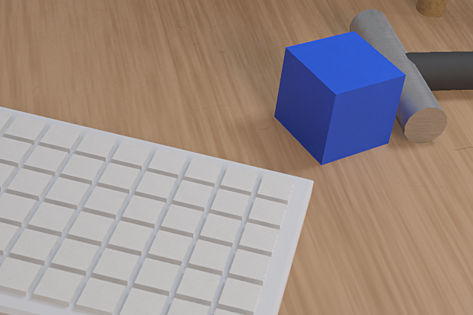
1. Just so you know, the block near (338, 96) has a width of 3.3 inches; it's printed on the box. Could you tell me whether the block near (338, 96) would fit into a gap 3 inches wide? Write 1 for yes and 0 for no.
0
